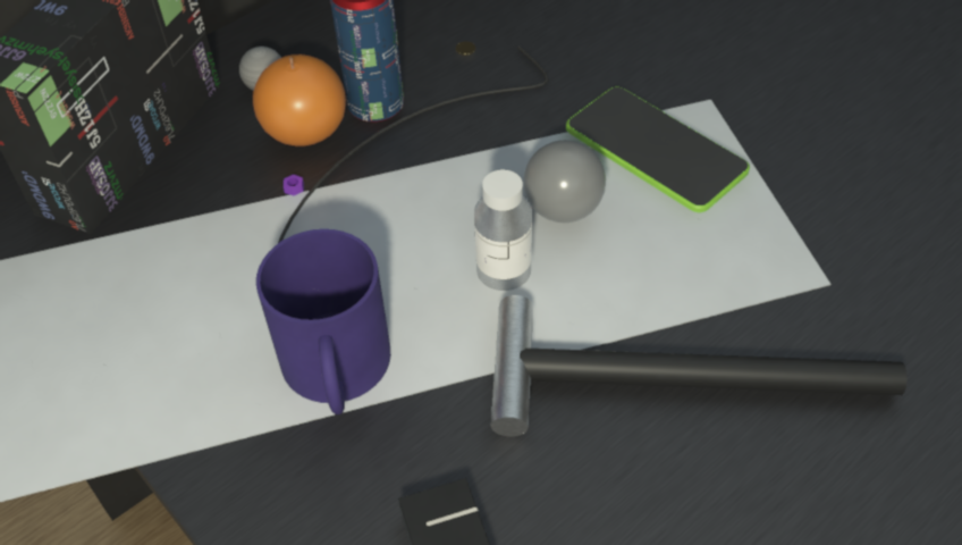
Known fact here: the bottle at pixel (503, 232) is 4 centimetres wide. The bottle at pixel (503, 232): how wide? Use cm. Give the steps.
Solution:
Actual span = 4.0 cm, as given
There's nothing to calculate: the width is 4.0 cm.
